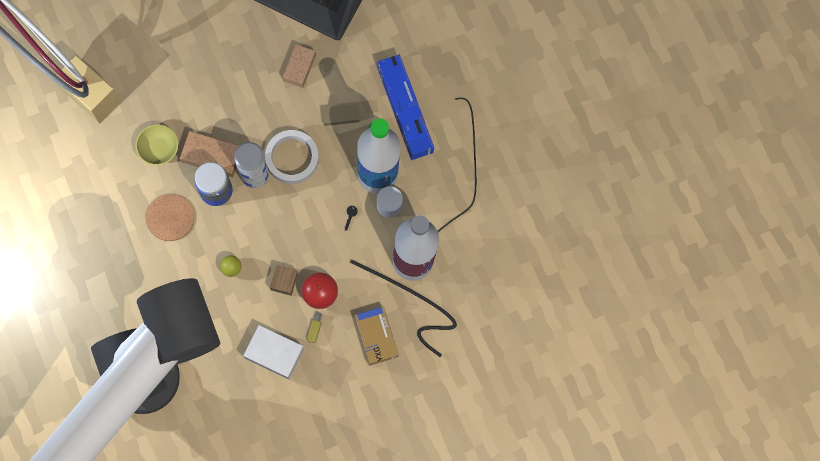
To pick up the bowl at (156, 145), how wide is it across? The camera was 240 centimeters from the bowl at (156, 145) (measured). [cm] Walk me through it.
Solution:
Depth = 240.0 cm (your figure)
Opposite edges: (135, 145), (177, 145)
Size in pixels = 177 − 135 = 42 px
Focal length ≈ 1310 px
Actual size = depth × size in pixels ÷ focal length = 240.0 × 42 ÷ 1310 = 7.7 cm
